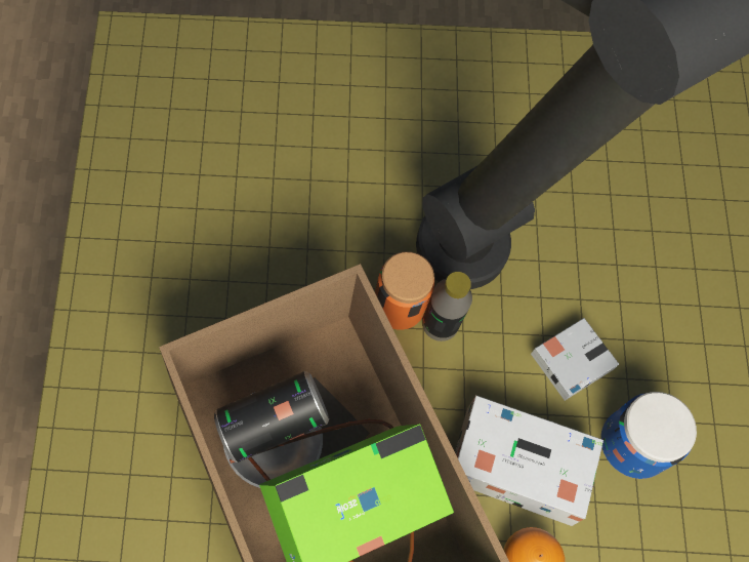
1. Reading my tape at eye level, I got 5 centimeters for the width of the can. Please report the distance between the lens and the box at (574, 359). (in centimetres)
107 centimeters
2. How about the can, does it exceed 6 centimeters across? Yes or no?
No
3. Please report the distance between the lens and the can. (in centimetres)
94 centimeters
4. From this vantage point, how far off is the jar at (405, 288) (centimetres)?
103 centimeters
